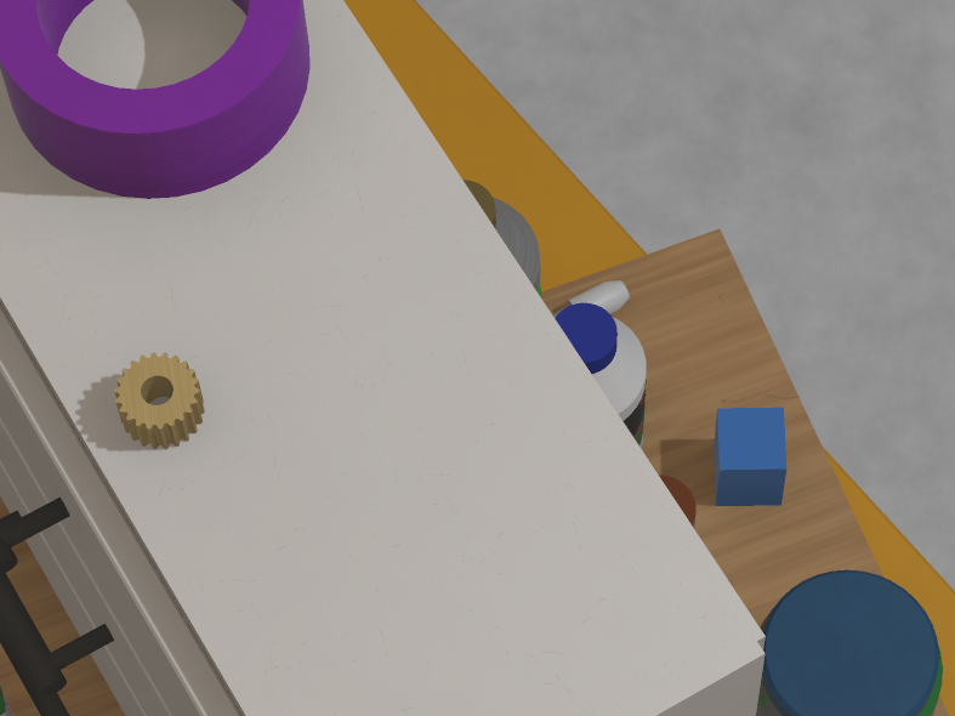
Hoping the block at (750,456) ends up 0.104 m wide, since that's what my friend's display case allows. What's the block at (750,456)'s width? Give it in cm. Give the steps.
Distance from the camera ≈ 154.9 cm
Edges: (714, 456), (785, 456)
Size in pixels = 785 − 714 = 71 px
Focal length ≈ 3320 px
Physical size = distance from the camera × size in pixels / focal length = 154.9 × 71 / 3320 = 3.3 cm
